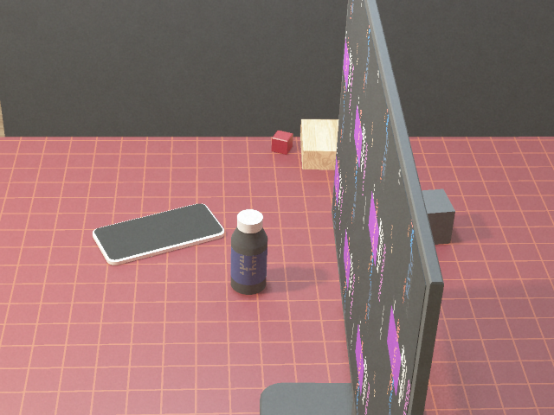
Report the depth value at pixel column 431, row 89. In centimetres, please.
191.6 cm

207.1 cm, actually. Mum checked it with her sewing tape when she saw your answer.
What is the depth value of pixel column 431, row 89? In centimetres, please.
207.1 cm

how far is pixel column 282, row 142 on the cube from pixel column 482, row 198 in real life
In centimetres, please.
31.8 cm

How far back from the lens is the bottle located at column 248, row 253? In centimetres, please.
136.6 cm

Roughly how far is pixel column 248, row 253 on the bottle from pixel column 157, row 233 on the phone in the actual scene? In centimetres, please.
18.2 cm

